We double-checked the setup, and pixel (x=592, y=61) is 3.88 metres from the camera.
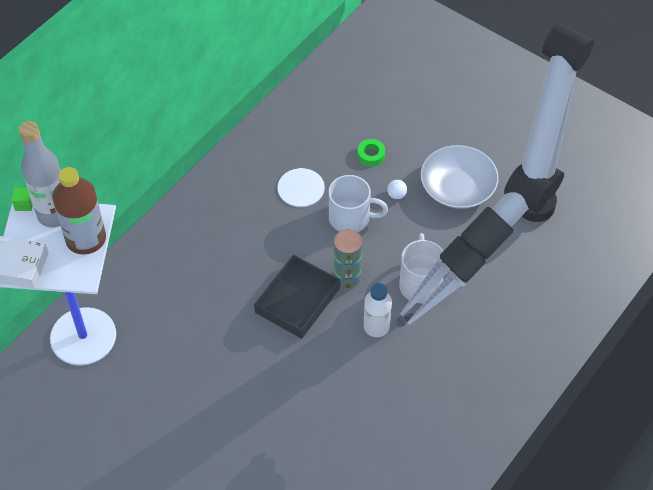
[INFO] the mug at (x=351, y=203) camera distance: 2.63 metres
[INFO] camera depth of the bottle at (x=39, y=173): 2.1 metres
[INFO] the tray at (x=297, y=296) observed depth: 2.51 metres
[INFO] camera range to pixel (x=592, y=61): 3.88 metres
